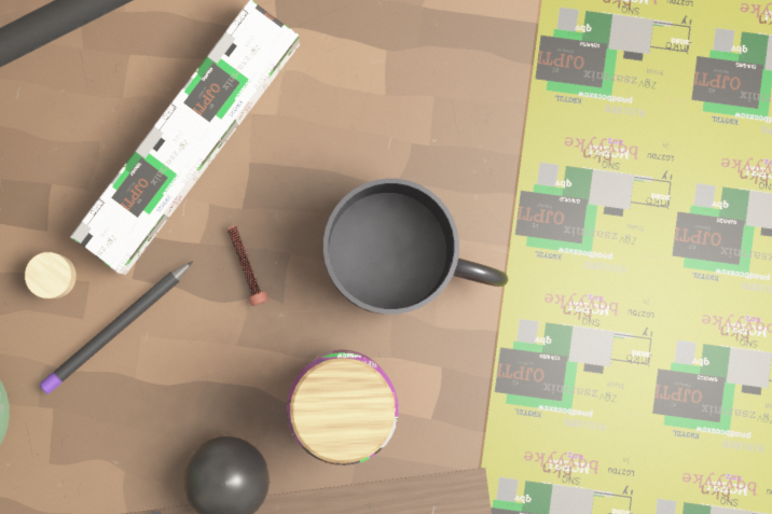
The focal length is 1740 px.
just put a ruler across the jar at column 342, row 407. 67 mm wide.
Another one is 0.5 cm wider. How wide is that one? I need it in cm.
7.2 cm
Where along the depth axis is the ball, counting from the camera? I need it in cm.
Approximately 112.7 cm
